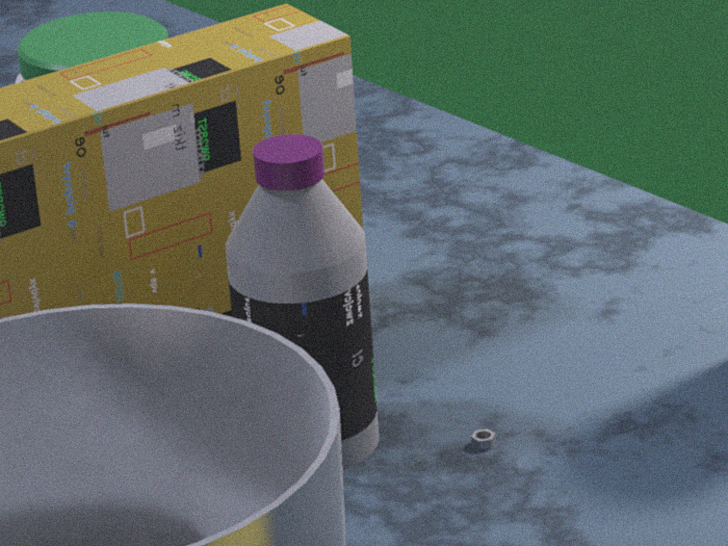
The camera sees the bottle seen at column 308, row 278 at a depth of 110.3 cm.
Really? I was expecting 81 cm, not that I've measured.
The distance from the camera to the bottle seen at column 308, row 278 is 110.3 cm.
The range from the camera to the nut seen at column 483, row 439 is 115.5 cm.
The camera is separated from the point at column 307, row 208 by 110.4 cm.
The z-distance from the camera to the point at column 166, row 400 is 106.8 cm.
